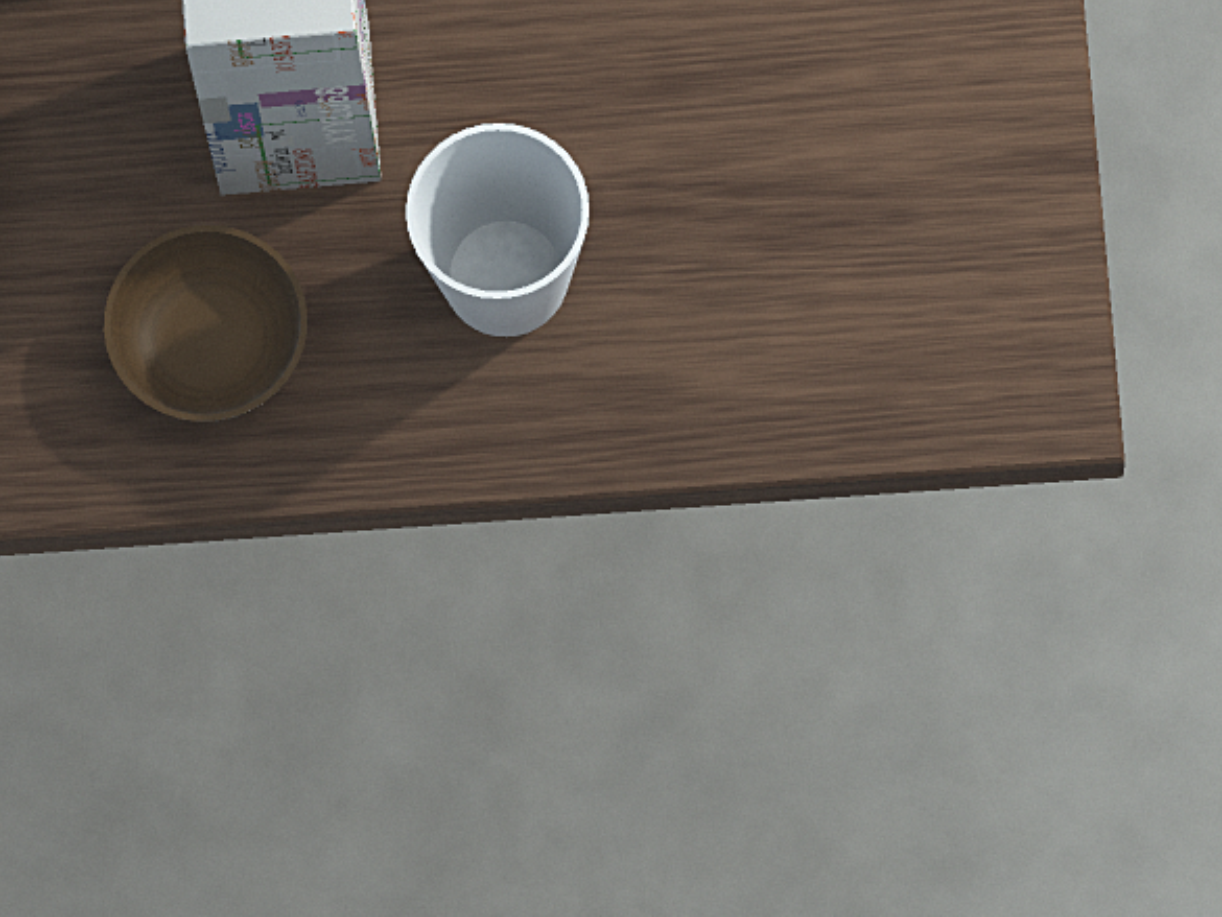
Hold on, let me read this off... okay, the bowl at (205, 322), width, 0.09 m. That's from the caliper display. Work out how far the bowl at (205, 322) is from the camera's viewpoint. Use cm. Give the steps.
Real size ≈ 9.0 cm (from the question)
Edges: (105, 323), (306, 323)
Size in pixels = 306 - 105 = 201 px
Focal length ≈ 7920 px
Depth = focal length × real size / size in pixels = 7920 × 9.0 / 201 = 354.6 cm
